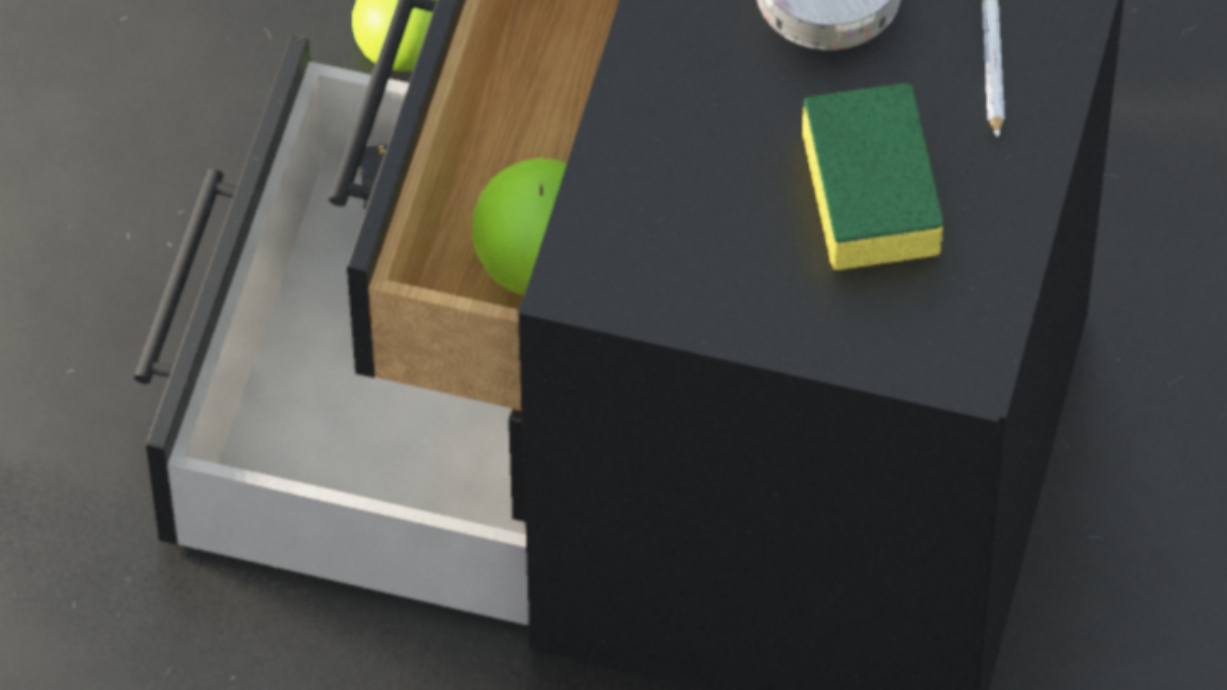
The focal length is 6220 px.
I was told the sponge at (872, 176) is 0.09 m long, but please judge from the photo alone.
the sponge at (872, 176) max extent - 0.1 m
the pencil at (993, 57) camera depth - 3.61 m
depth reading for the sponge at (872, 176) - 3.53 m
